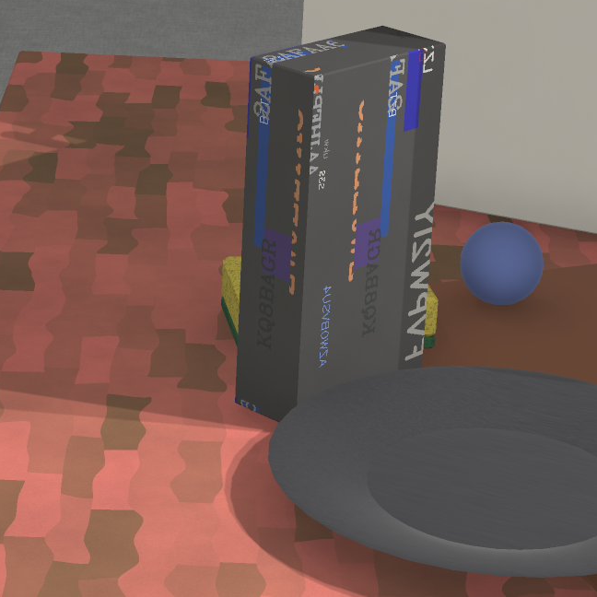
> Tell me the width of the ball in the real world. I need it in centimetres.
4.2
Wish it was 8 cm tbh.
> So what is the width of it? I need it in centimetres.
4.2
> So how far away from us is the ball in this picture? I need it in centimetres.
109.7
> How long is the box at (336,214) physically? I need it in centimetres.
15.7
